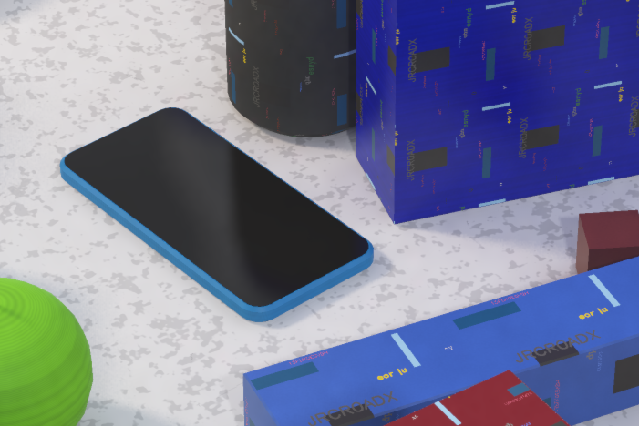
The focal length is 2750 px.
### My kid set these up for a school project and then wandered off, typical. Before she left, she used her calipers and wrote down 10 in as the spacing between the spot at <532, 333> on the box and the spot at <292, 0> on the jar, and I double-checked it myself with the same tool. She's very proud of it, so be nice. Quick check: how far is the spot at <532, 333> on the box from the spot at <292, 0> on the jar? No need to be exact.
10 in

